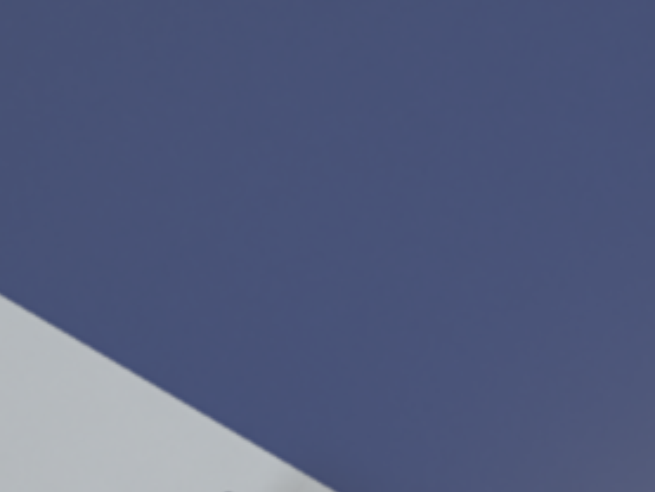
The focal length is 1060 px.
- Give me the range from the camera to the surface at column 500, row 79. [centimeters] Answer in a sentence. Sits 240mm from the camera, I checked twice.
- It's 24 cm.
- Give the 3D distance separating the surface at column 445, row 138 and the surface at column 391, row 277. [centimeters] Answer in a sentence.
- I get 4 cm.
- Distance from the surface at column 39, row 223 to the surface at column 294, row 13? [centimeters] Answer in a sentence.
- It comes to 8 cm.
